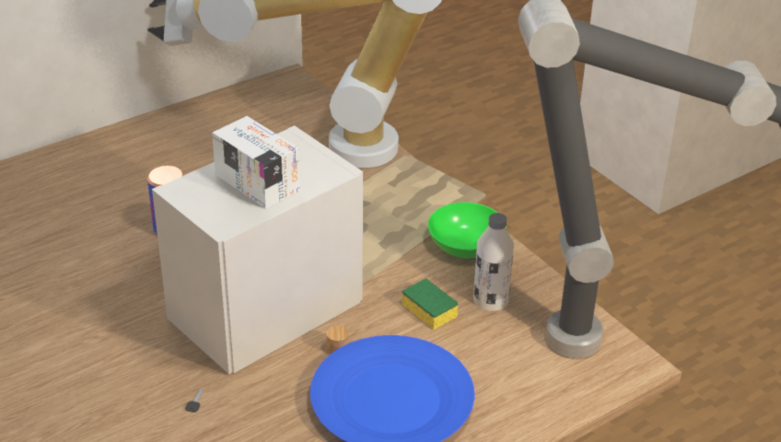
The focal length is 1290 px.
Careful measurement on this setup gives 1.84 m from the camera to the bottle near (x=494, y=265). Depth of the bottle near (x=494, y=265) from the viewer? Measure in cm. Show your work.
Distance from the camera = 184.0 cm (from the question)
So the depth is 184.0 cm.
